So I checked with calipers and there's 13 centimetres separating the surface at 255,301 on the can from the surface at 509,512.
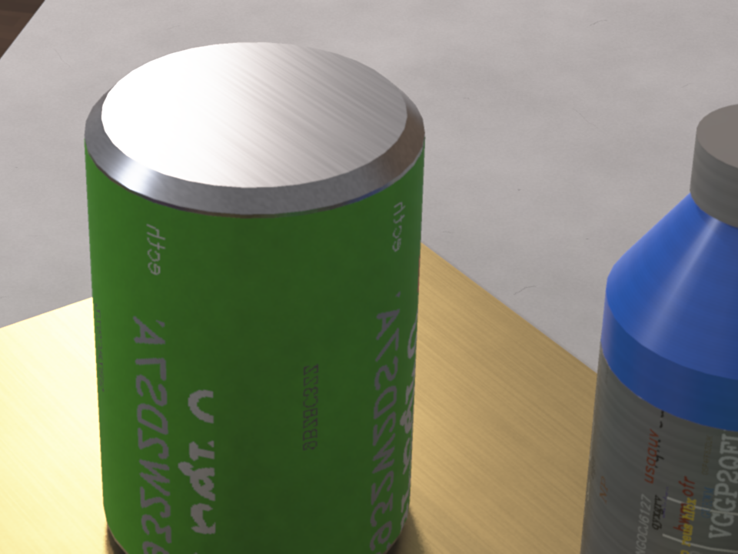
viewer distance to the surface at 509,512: 63.9 centimetres.
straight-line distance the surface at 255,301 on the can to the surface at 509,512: 13 centimetres.
